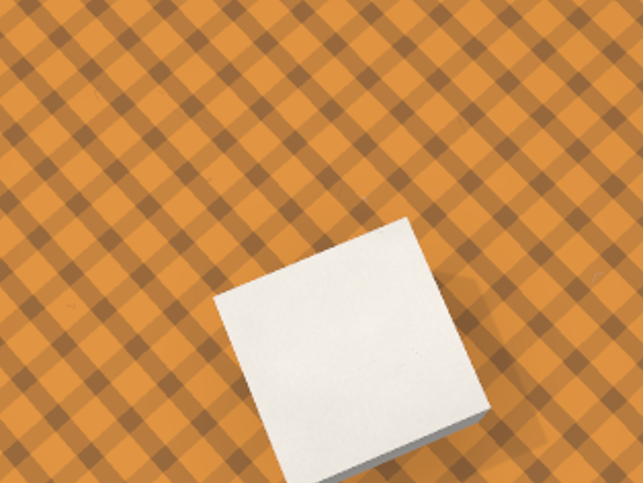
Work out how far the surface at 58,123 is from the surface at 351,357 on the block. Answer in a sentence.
My estimate is 13.5 centimetres.
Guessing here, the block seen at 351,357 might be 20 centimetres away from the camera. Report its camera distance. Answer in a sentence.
The block seen at 351,357 sits about 21.6 centimetres away.
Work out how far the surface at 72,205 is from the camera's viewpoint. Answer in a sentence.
It's roughly 29 centimetres from the lens.
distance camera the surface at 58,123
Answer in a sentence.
I'd estimate 29.7 centimetres.
